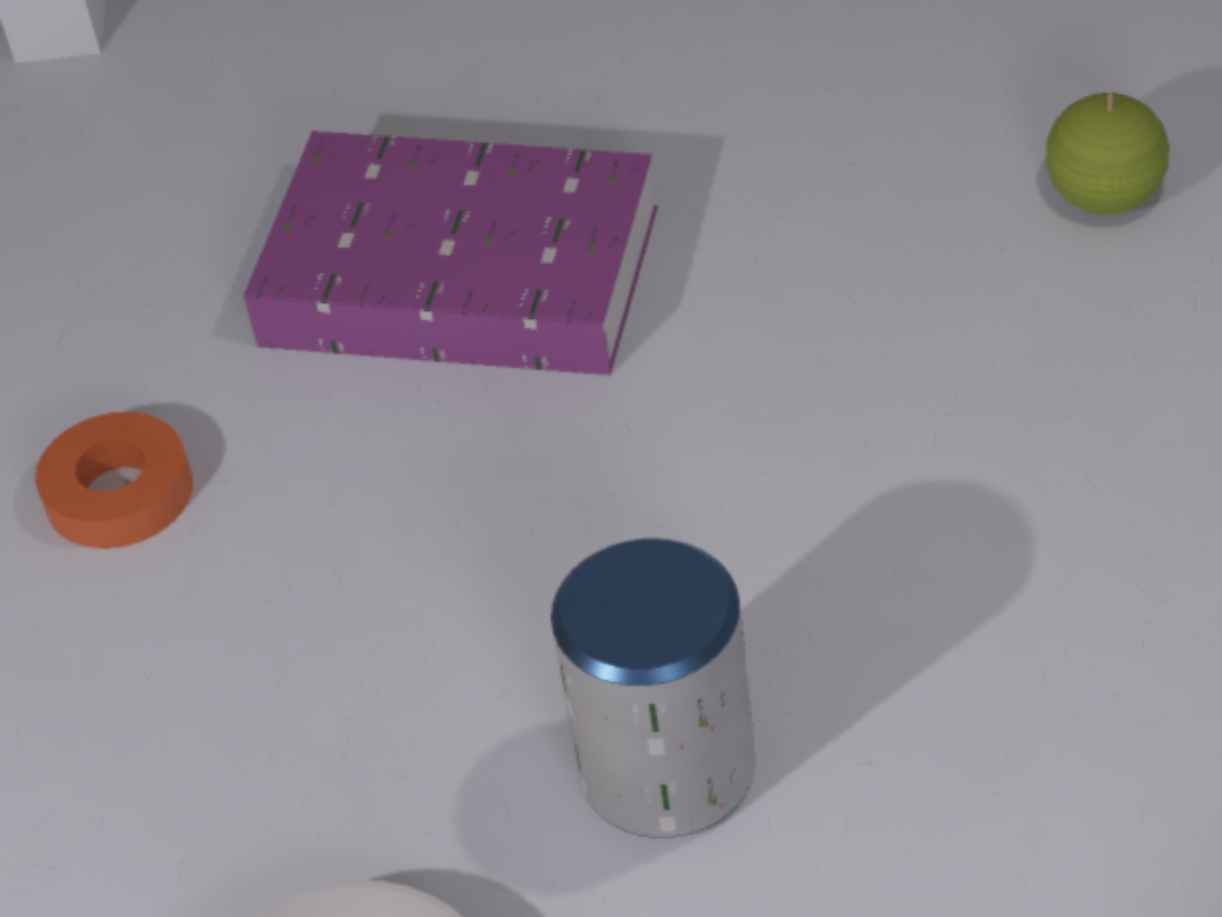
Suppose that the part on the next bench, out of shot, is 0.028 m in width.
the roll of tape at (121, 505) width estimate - 0.07 m.
